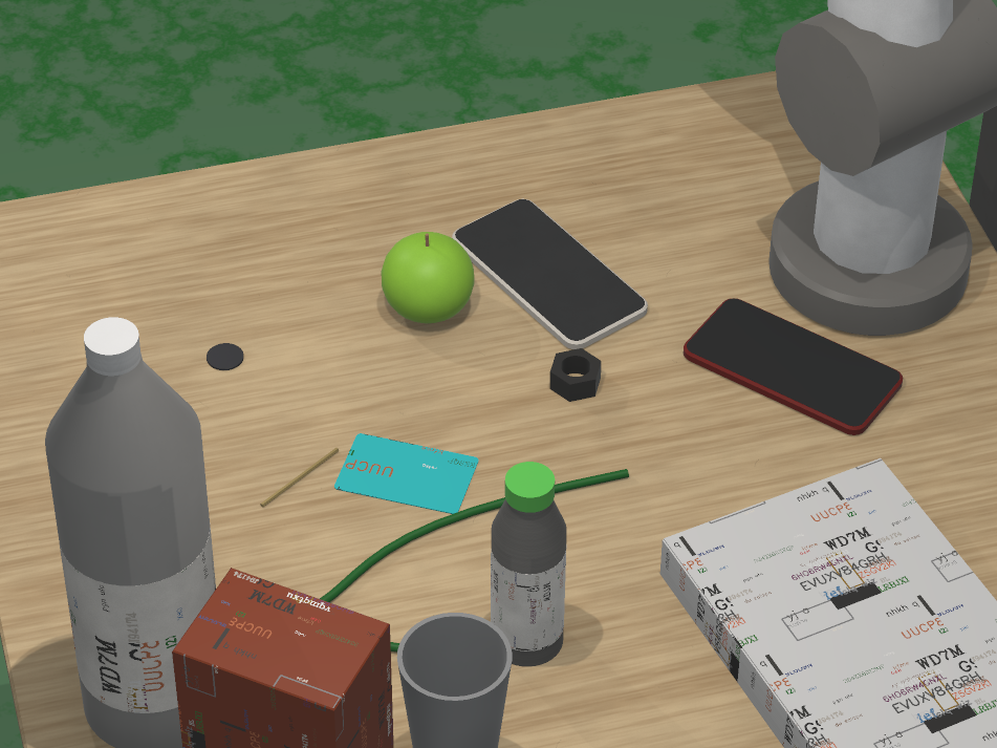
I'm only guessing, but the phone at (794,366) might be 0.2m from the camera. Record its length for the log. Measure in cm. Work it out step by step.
Depth ≈ 204.8 cm
Edge pixels: (702, 325), (884, 407)
Apparent size = √((884 − 702)² + (407 − 325)²) = 200 px
Focal length ≈ 2960 px
Real size = depth × apparent size ÷ focal length = 204.8 × 200 ÷ 2960 = 13.8 cm
